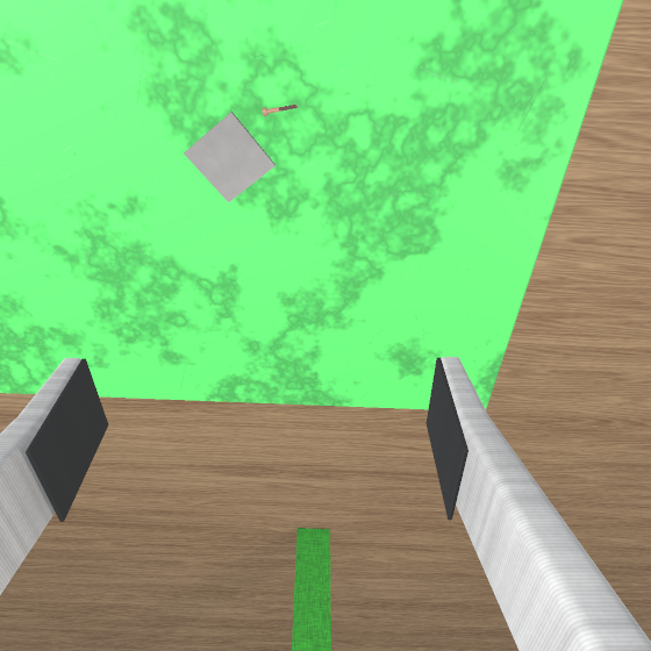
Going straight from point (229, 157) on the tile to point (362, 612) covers 87.9 inches.
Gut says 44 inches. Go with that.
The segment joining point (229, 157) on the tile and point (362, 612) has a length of 87.9 inches.
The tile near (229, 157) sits 14.9 inches from the camera.
